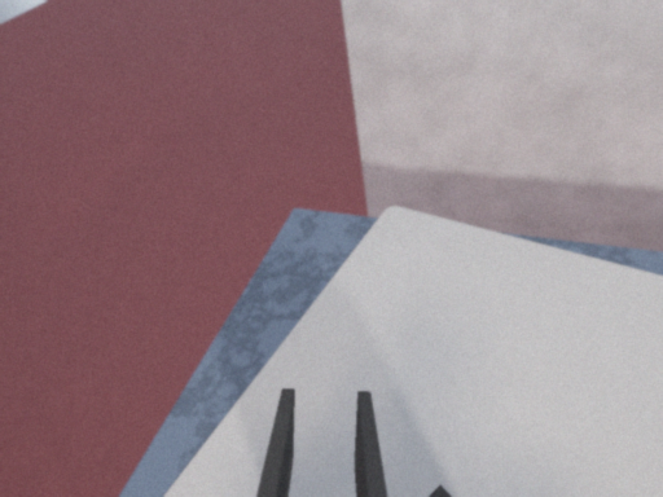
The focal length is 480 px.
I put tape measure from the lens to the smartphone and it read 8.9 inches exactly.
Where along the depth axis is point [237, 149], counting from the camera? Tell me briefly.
Around 83 inches.

